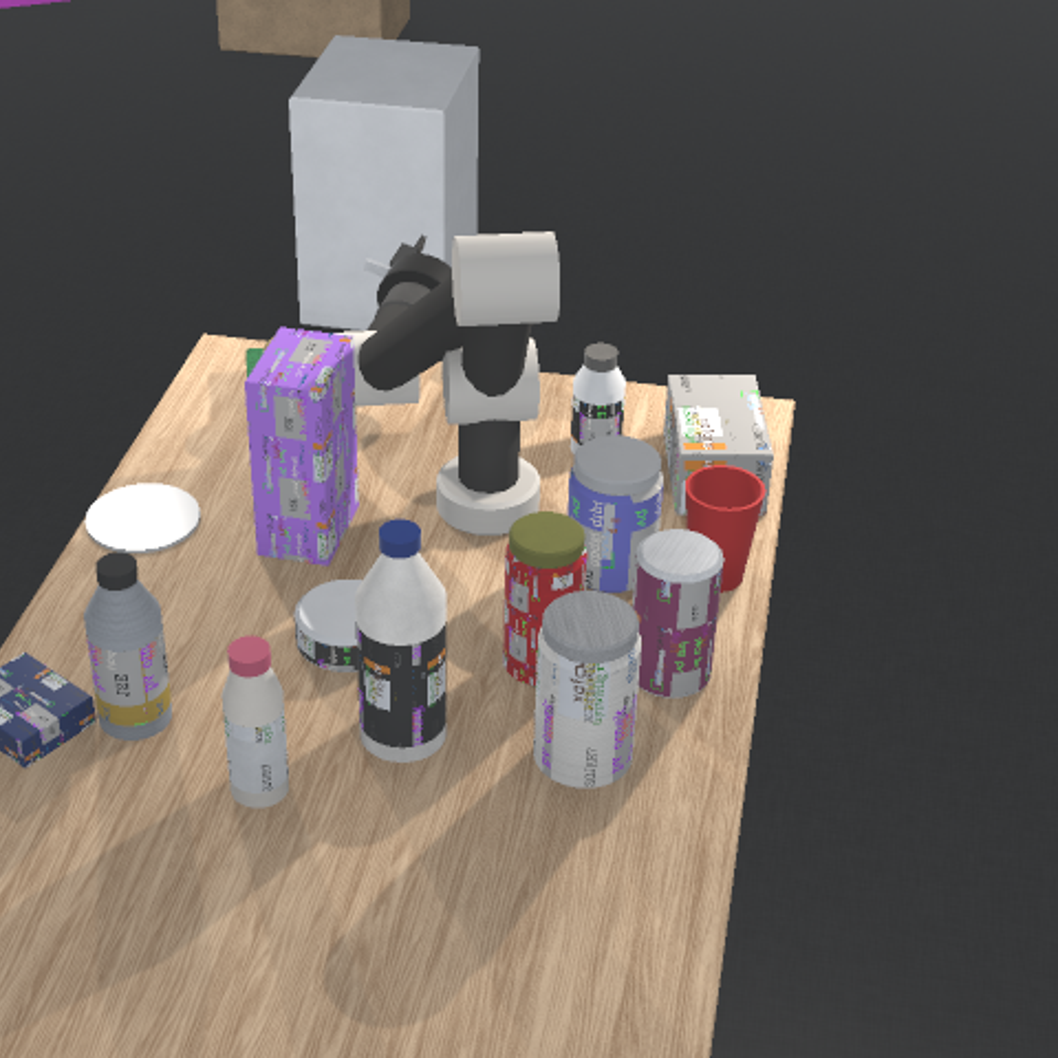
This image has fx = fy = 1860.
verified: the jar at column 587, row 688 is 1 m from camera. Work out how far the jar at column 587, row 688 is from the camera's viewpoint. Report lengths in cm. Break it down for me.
Distance = 100.0 cm (as stated)
No estimate is needed, so the answer is 100.0 cm.
